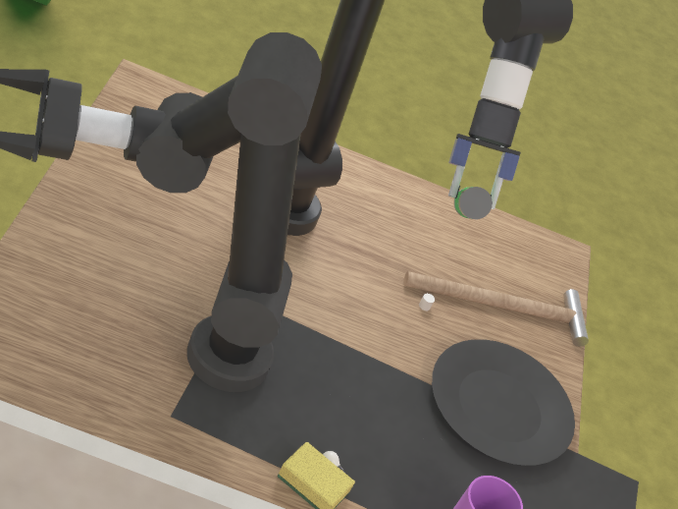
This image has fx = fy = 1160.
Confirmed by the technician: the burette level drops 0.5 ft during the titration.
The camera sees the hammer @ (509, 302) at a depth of 6 ft.
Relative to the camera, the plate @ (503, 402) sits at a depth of 6 ft.
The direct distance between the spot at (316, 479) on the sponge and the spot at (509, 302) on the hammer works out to 2 ft.
